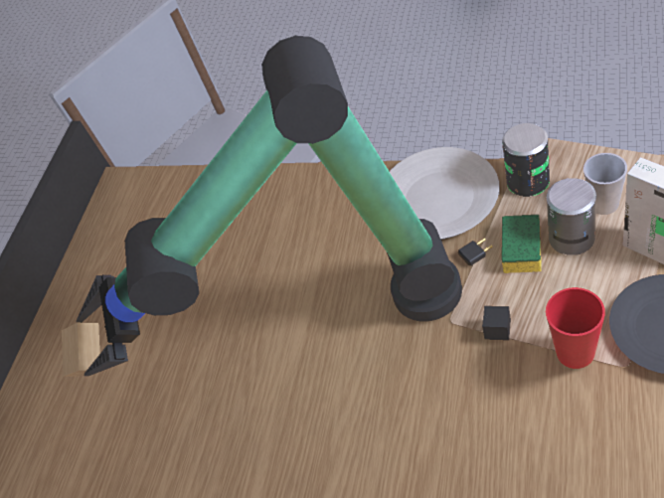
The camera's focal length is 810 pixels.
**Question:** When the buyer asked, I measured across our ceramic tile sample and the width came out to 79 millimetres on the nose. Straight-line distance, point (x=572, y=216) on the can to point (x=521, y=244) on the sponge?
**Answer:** 104 millimetres

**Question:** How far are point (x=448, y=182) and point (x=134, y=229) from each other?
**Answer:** 614 millimetres

